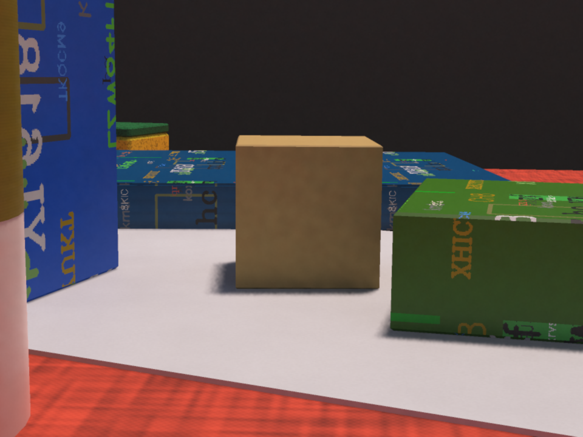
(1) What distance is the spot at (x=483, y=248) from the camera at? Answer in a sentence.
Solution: I'd say 23.2 cm.
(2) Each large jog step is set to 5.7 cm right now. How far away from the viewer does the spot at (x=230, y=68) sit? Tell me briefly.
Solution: About 89.3 cm from the camera.
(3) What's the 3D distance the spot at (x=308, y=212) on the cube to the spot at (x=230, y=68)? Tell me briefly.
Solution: Looks like 62.9 cm.
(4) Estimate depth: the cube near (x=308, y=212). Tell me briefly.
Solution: Somewhere near 28.3 cm.
